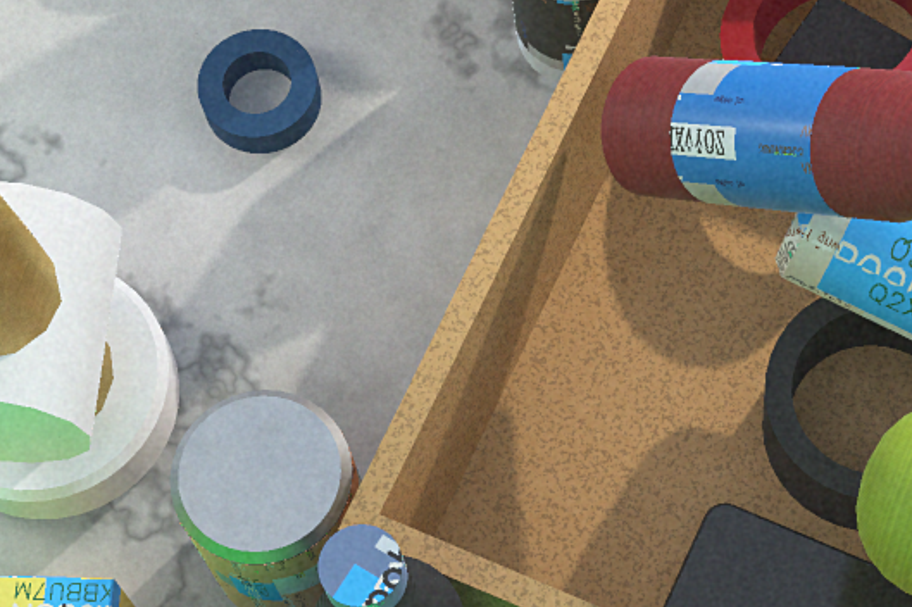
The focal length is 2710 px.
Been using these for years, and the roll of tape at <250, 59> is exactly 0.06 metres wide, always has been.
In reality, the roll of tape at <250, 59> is 0.06 metres wide.
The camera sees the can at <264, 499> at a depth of 1.21 metres.
